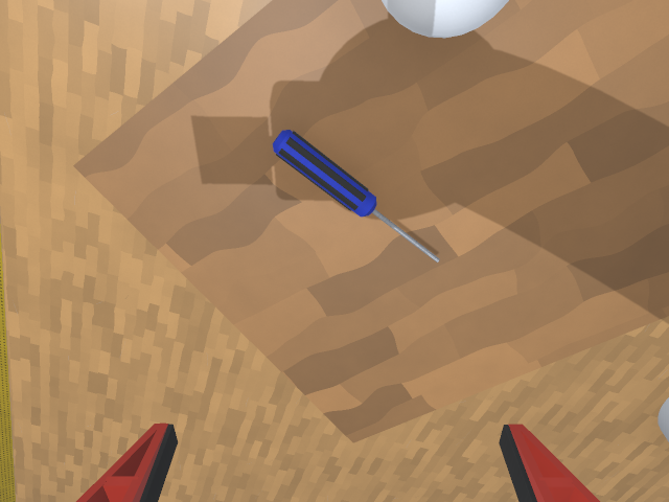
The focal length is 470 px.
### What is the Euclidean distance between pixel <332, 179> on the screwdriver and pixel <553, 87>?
About 13.3 cm

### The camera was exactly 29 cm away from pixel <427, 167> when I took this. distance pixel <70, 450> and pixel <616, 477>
About 52.3 cm

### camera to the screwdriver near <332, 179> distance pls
About 27.9 cm

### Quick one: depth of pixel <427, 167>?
29 cm

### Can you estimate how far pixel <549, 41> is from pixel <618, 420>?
About 32.5 cm

